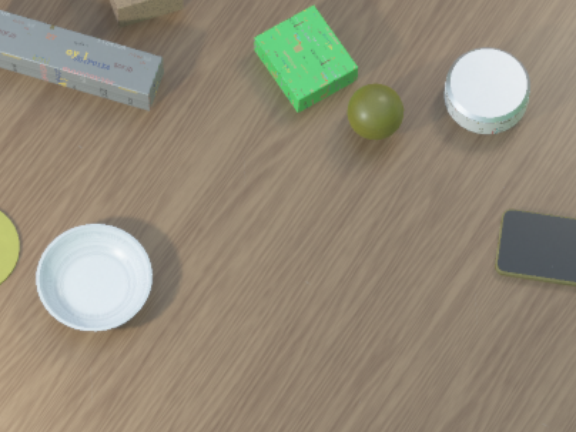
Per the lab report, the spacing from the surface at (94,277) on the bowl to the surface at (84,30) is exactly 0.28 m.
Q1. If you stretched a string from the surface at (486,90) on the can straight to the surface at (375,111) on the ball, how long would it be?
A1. I get 0.12 m.

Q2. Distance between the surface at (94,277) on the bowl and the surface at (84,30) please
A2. According to the information above, 0.28 m.

